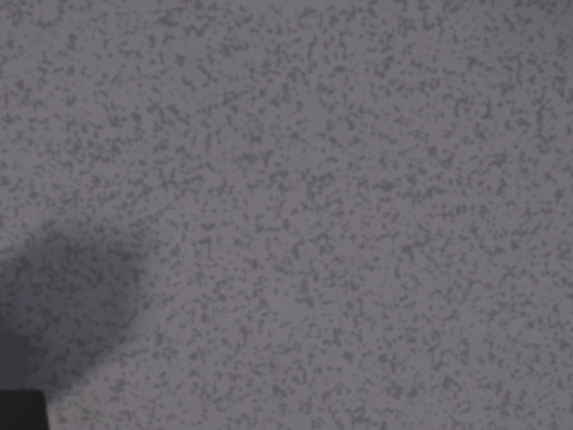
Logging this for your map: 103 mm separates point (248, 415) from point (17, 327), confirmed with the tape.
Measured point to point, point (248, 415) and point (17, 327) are 103 mm apart.
